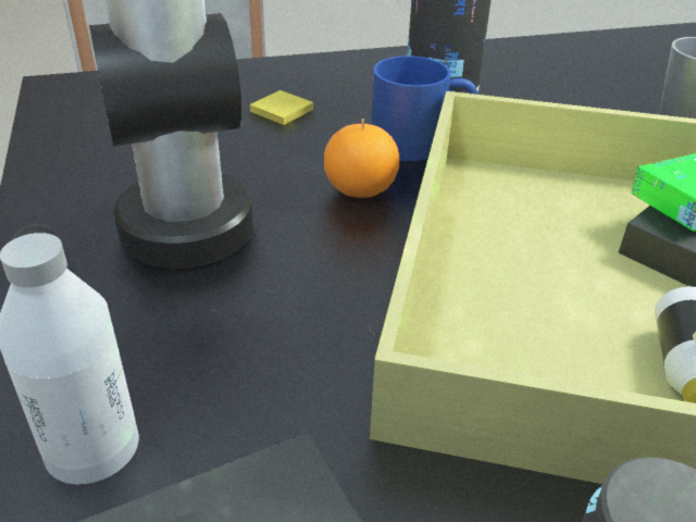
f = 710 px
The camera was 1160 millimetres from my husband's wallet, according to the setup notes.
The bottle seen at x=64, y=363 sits 380 millimetres from the camera.
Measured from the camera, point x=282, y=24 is 3687 millimetres away.
